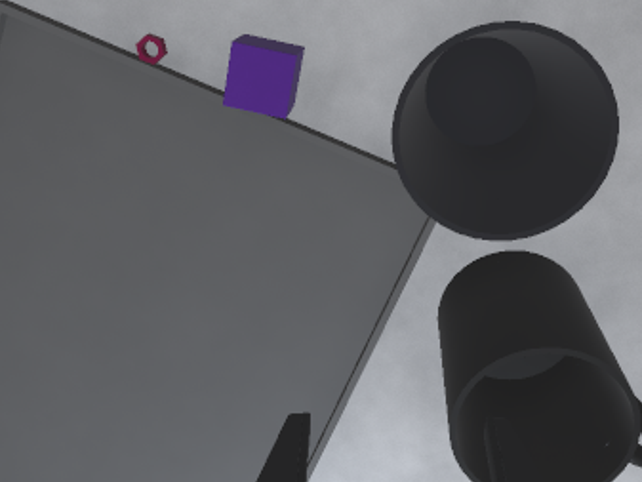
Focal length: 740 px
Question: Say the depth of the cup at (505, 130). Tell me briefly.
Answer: Its depth is about 370 mm.

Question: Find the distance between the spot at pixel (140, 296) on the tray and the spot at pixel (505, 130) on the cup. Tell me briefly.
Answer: Around 223 mm.

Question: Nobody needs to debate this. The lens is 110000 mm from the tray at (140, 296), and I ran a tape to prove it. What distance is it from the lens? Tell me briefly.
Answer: About 428 mm, going by the photo. Is 110000 mm a typo?

